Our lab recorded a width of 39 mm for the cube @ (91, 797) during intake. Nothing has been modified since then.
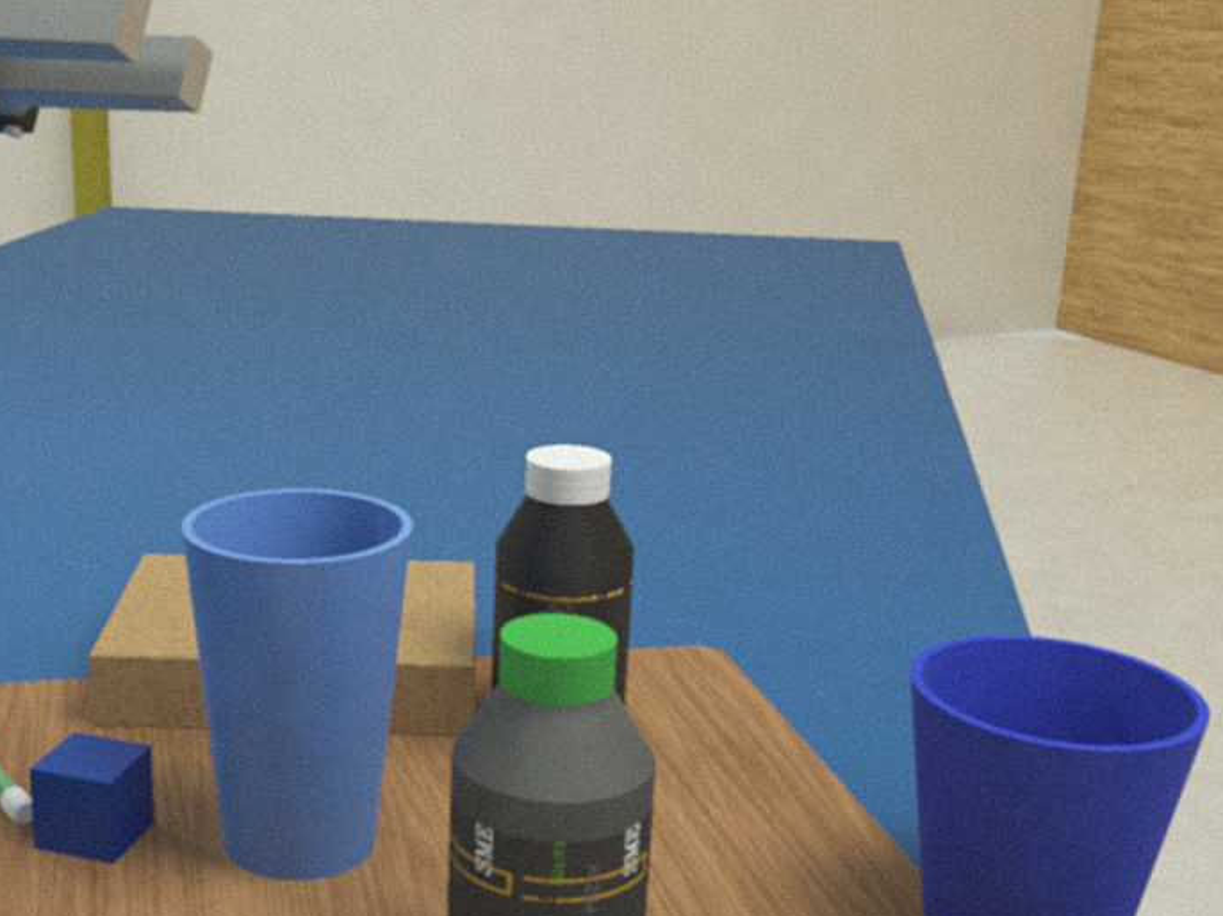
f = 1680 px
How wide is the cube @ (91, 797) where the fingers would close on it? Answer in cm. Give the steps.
Physical size ≈ 3.9 cm (given)
There's nothing to calculate: the width is 3.9 cm.
